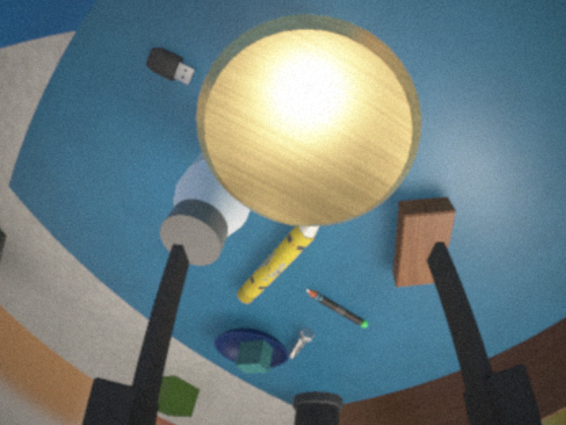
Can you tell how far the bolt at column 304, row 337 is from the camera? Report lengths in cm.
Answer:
32.6 centimetres.
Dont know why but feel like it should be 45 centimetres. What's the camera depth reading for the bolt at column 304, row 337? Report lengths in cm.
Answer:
32.6 centimetres.
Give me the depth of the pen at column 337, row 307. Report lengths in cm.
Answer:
29.9 centimetres.
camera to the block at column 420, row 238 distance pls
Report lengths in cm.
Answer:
21.9 centimetres.
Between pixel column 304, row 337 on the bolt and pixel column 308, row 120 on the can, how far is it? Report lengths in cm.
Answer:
30 centimetres.
